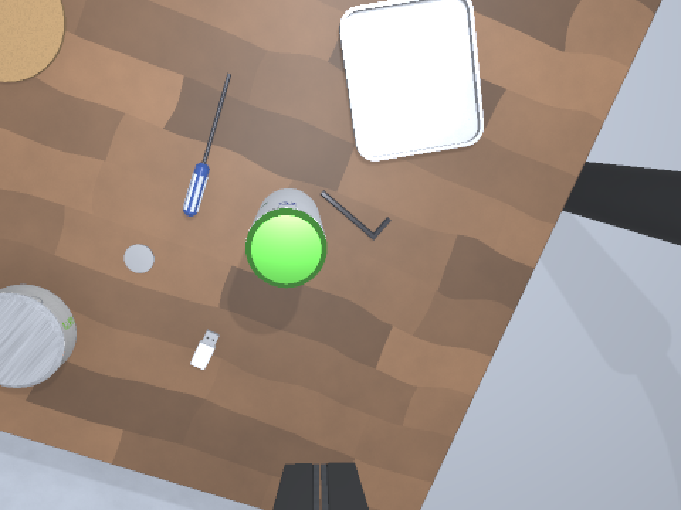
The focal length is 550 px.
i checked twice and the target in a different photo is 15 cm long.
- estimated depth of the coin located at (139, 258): 47.8 cm.
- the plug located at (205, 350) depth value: 49.5 cm.
